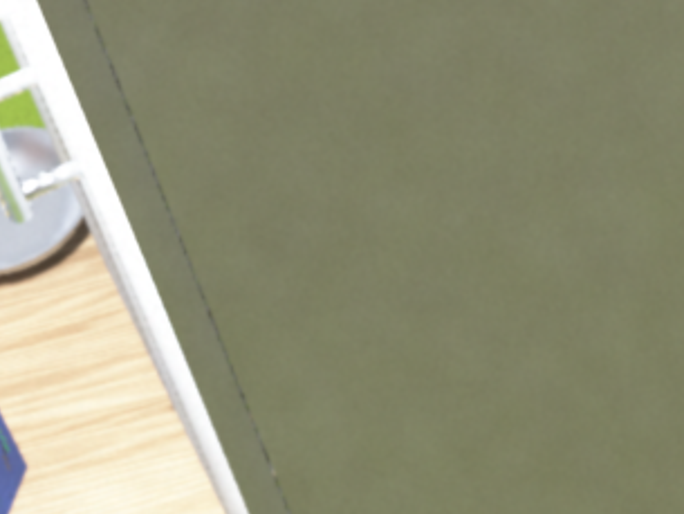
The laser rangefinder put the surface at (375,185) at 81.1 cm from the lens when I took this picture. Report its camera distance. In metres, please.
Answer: 0.811 m
